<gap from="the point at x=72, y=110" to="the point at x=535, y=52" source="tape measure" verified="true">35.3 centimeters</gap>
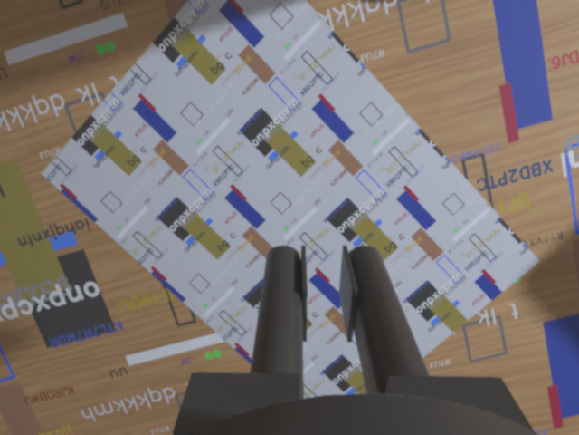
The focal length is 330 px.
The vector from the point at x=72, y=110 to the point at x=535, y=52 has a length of 35.3 centimeters.
